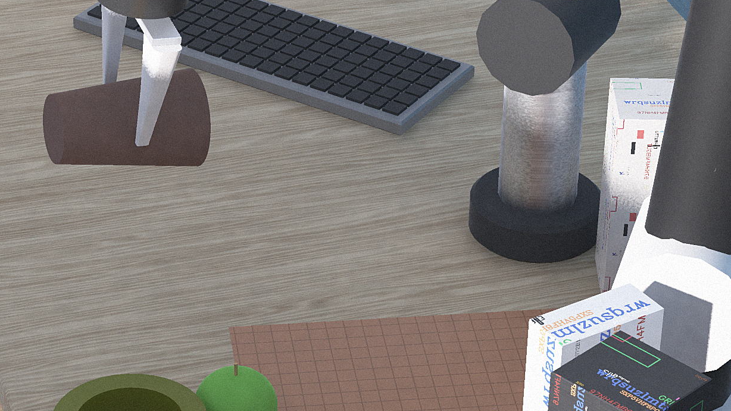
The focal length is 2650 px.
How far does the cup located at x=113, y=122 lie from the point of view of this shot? Approximately 6.4 ft.
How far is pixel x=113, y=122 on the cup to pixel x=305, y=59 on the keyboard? Approximately 1.6 ft.
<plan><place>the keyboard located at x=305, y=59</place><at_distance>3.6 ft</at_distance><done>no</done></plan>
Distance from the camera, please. Approximately 7.9 ft.
